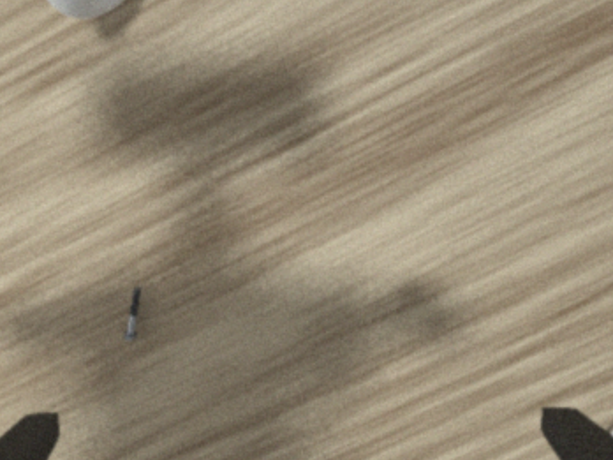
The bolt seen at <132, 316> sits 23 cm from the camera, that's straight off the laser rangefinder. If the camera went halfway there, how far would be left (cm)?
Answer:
It works out to 11.5 cm.
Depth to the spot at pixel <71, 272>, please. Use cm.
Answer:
It's 22.8 cm away.
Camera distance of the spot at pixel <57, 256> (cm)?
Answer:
The camera is 22.6 cm from the spot at pixel <57, 256>.
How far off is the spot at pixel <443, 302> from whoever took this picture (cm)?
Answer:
It's 24 cm away.
